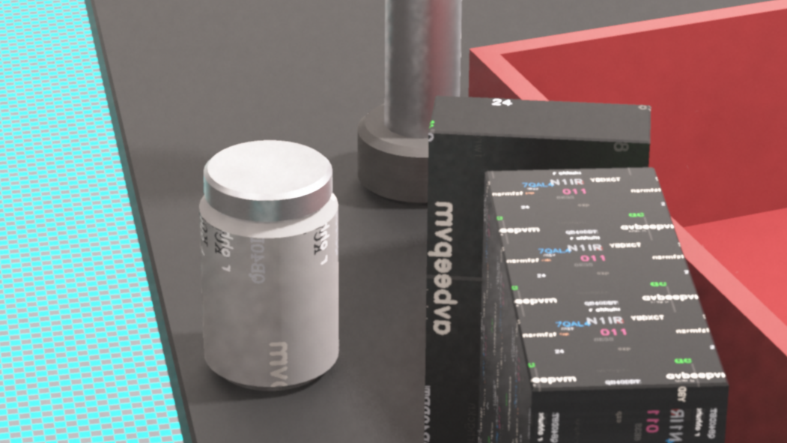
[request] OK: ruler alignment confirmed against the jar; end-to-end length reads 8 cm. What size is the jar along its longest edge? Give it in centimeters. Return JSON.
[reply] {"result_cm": 8}
